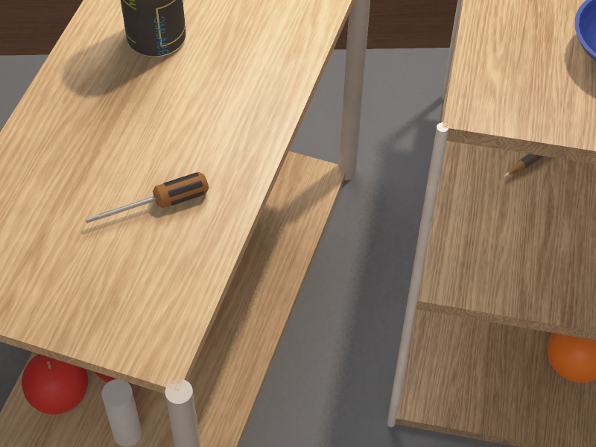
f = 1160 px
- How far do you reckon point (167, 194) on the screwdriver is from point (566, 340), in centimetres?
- The direct distance between point (167, 194) on the screwdriver and point (566, 340) works out to 44.6 cm.
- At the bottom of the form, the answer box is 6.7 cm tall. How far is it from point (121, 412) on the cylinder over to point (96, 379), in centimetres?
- In the real scene, point (121, 412) on the cylinder and point (96, 379) are separated by 11.1 cm, point to point.
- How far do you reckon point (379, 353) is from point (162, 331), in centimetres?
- The straight-line distance between point (379, 353) and point (162, 331) is 38.5 cm.
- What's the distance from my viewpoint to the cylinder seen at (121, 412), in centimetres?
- Measured from the camera, the cylinder seen at (121, 412) is 106.7 cm away.
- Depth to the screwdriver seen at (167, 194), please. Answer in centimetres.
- Measured from the camera, the screwdriver seen at (167, 194) is 92.2 cm away.
